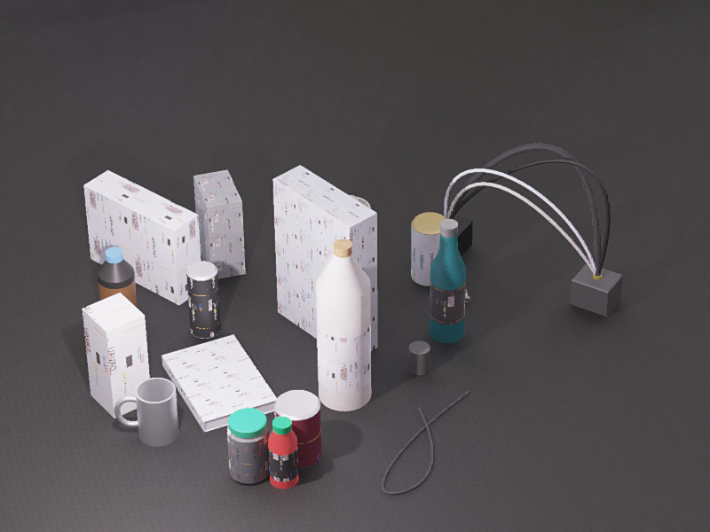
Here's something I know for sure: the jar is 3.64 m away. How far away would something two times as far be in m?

That would be 7.28 m.

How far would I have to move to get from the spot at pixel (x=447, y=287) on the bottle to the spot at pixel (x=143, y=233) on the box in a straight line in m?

Going straight from the spot at pixel (x=447, y=287) on the bottle to the spot at pixel (x=143, y=233) on the box covers 0.55 m.

